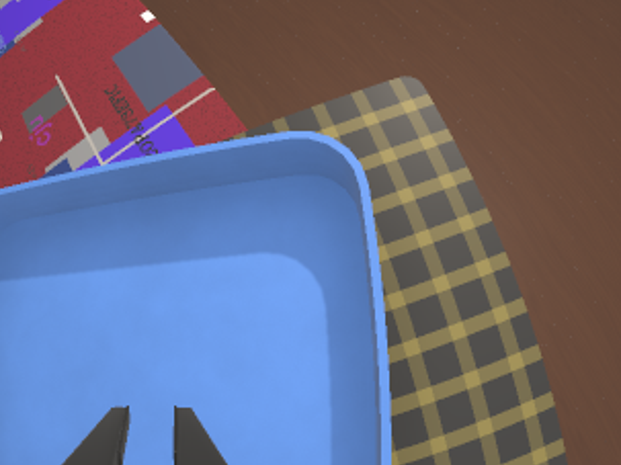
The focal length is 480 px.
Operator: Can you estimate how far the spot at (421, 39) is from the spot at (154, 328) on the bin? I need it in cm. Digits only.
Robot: 125.3
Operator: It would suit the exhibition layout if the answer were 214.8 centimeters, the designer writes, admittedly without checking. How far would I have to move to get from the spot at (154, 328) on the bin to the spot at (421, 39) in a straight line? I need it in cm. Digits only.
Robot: 125.3
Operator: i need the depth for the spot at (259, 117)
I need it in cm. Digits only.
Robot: 125.9
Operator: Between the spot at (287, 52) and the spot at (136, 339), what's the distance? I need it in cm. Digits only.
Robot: 119.2
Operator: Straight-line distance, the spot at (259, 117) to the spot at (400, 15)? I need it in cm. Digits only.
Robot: 54.7
